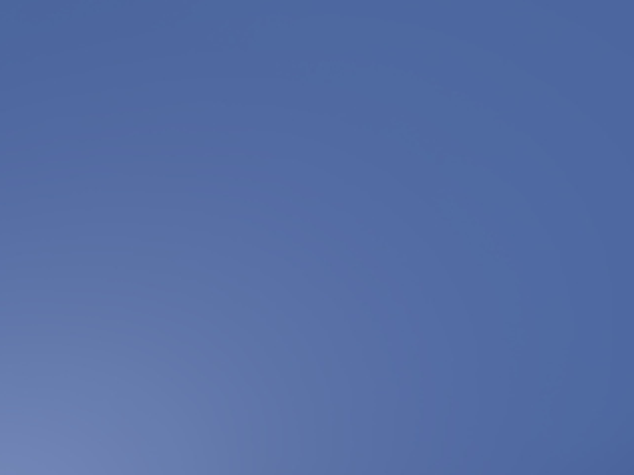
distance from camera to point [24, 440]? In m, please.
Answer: Around 0.23 metres.
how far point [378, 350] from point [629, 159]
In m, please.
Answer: 0.06 metres or so.
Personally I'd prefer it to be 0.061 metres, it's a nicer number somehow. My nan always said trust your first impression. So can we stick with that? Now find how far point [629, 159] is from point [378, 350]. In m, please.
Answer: Straight line: 0.06 metres.
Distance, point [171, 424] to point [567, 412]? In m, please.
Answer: Approximately 0.088 metres.
